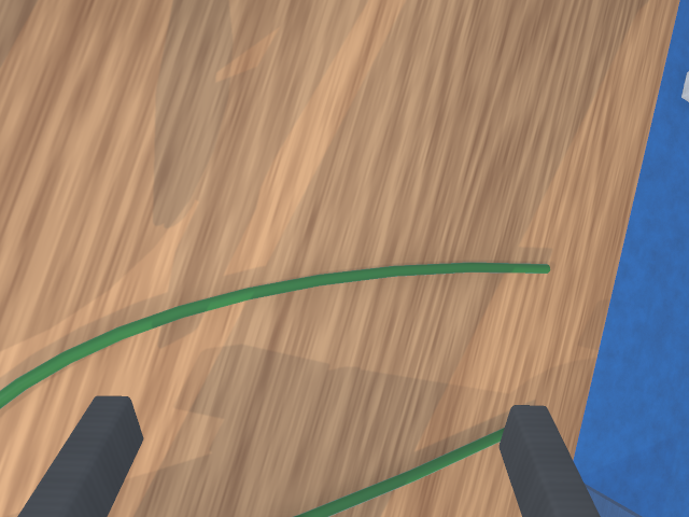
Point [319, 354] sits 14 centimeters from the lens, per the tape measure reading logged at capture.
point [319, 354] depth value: 14 centimeters
